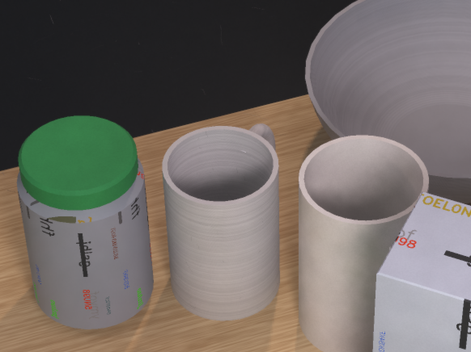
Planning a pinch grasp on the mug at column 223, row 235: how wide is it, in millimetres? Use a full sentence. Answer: The mug at column 223, row 235 has a width of 64 millimetres.
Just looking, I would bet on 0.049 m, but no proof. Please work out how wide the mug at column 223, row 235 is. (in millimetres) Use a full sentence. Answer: In reality, the mug at column 223, row 235 is 64 millimetres wide.
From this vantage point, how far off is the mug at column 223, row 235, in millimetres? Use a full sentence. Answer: The distance from the camera to the mug at column 223, row 235 is 993 millimetres.
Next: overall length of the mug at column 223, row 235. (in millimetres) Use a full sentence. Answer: The longest visible dimension of the mug at column 223, row 235 is 115 millimetres.
